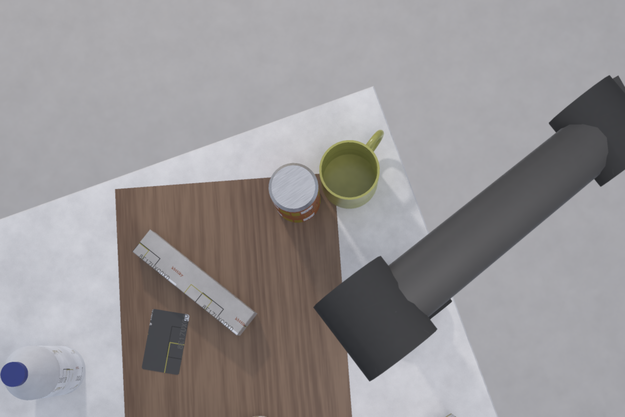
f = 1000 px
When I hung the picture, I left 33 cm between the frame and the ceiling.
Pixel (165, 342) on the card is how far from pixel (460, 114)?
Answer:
105.4 cm
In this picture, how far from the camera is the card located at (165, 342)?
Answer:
141.4 cm
